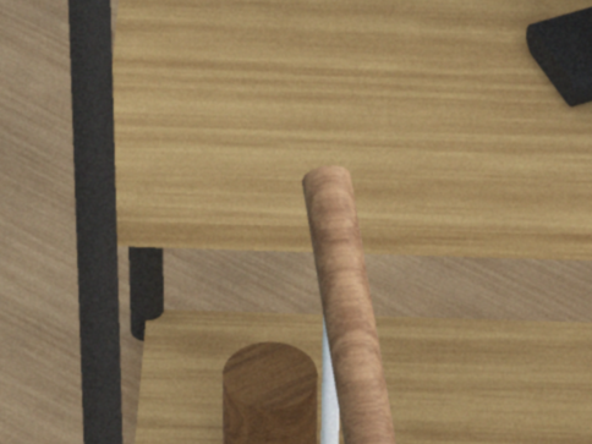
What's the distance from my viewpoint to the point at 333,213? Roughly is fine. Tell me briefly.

Close to 81 cm.

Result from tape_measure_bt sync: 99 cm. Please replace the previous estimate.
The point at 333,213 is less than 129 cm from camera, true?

Yep

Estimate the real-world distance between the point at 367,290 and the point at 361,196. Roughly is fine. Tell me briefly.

I get 137 cm.

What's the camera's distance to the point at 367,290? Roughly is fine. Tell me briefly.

It's 98 cm away.

